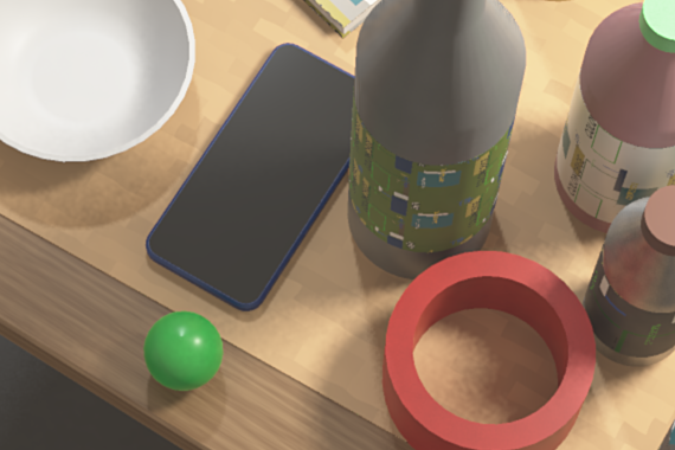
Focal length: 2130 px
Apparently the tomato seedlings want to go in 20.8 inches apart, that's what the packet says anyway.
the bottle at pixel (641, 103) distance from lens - 38.8 inches
